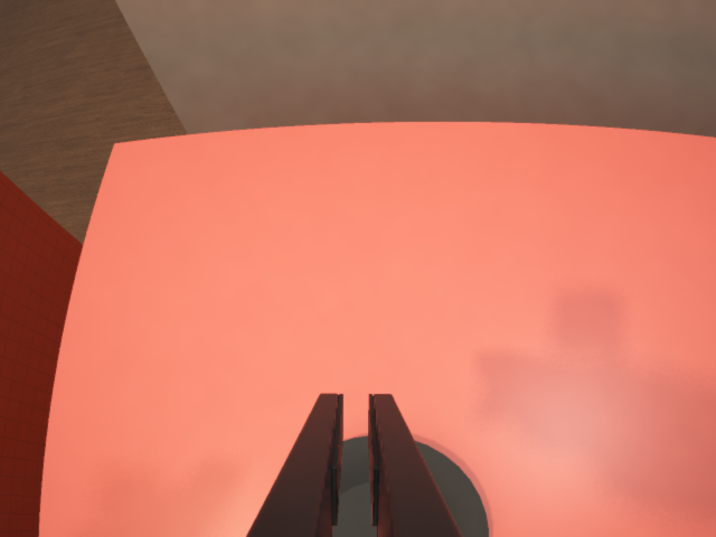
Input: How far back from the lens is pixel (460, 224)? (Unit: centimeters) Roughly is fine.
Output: 40 cm
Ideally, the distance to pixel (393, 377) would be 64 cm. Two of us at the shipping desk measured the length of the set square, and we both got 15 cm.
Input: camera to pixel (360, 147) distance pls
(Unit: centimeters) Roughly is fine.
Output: 44 cm
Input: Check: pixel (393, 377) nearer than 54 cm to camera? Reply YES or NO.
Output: YES
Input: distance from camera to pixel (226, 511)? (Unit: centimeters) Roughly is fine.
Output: 32 cm
